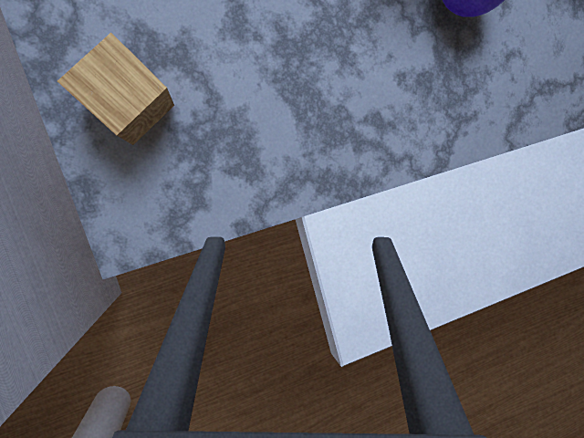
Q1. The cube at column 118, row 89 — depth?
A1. 19.4 cm

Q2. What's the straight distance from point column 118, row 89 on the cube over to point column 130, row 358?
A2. 87.3 cm

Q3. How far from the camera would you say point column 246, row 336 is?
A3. 94.1 cm

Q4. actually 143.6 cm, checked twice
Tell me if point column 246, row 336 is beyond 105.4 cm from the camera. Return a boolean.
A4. True

